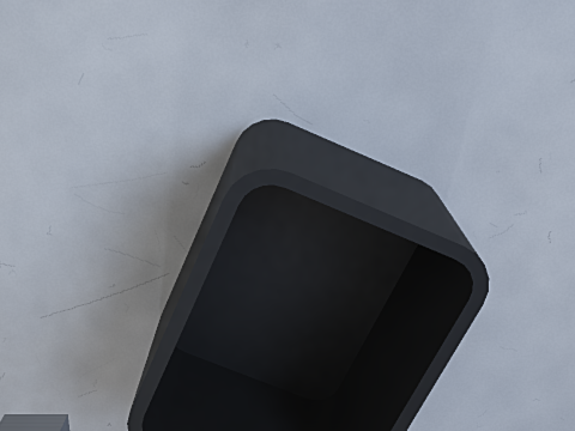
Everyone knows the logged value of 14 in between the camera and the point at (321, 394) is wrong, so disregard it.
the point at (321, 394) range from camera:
11.4 in
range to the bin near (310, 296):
10.8 in
